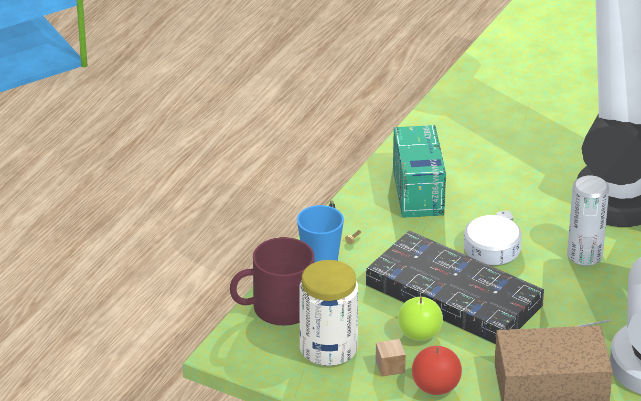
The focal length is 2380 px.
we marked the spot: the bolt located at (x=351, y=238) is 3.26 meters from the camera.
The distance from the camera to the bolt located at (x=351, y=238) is 3.26 meters.
